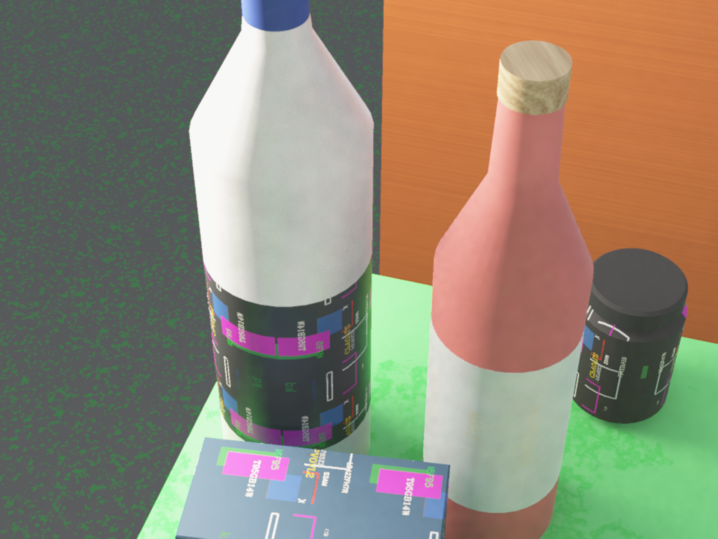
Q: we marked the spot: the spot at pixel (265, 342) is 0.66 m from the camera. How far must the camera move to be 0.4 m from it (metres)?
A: 0.26 m
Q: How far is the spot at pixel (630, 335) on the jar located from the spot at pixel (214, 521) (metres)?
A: approximately 0.259 m
